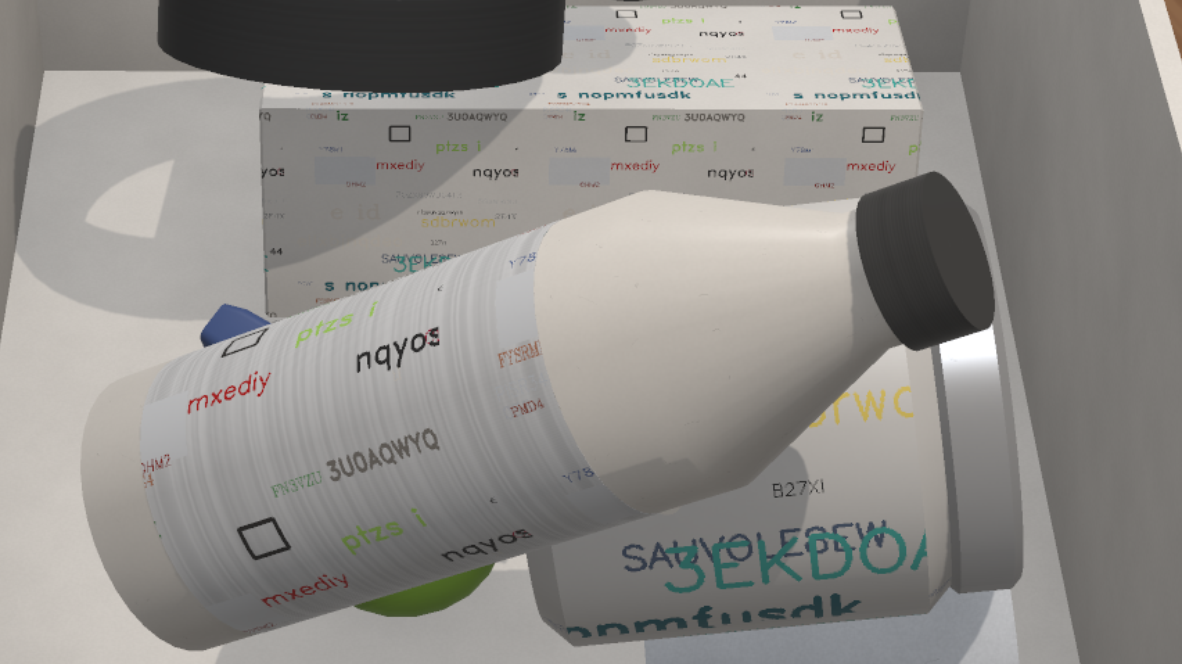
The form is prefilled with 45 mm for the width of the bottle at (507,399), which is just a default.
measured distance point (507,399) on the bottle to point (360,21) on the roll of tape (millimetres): 226
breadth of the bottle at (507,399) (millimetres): 57
